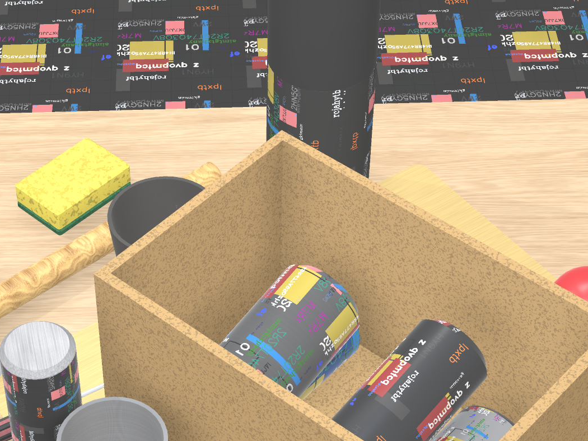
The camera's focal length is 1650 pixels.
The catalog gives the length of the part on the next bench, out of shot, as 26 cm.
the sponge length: 9 cm
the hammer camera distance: 133 cm
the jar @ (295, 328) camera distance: 114 cm
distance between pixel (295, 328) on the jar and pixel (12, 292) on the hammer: 29 cm
